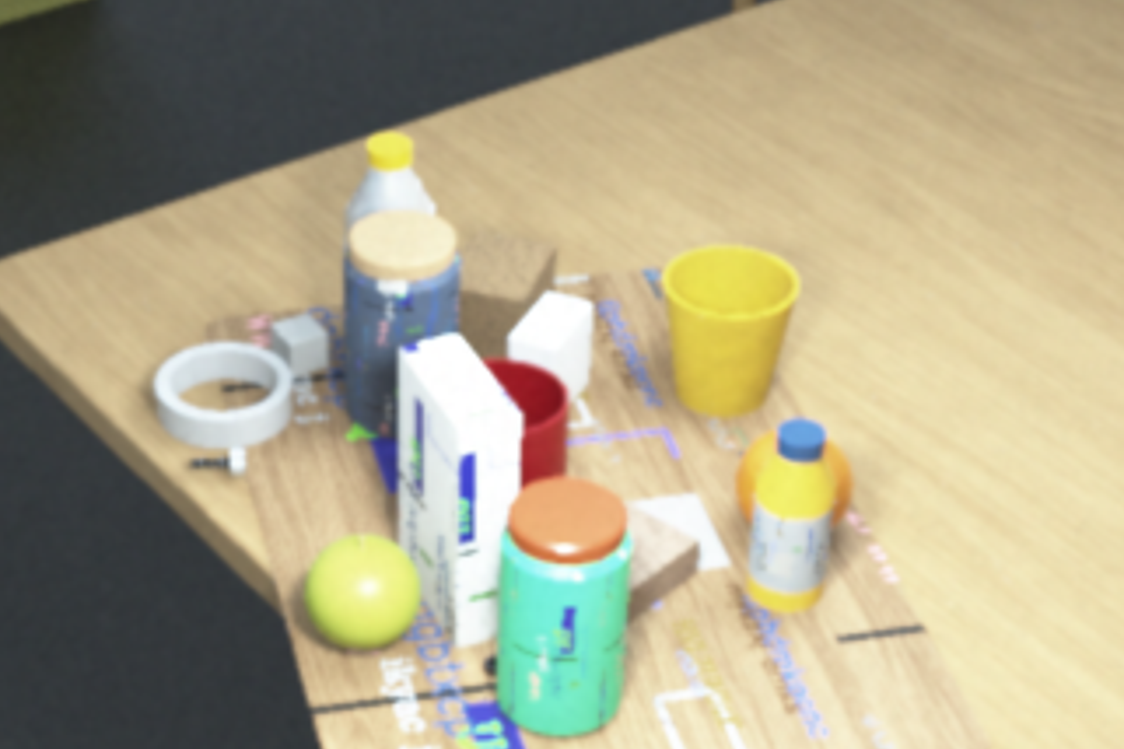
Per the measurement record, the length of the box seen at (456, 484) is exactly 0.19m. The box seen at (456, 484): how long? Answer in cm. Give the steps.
Actual span ≈ 19.0 cm (your figure)
Answer: 19.0 cm
